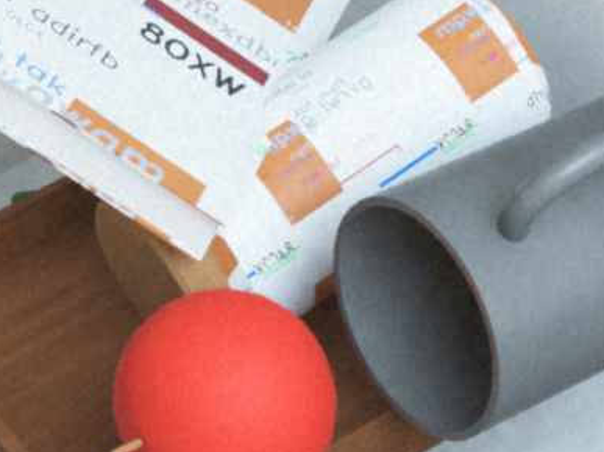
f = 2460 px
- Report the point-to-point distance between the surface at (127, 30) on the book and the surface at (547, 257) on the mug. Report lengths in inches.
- 6.9 inches.
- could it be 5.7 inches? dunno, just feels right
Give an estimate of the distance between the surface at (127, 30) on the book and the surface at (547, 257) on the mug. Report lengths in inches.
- 6.9 inches.
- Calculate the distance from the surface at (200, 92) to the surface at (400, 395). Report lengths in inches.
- 4.9 inches.
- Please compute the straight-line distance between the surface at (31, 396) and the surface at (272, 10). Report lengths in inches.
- 6.3 inches.
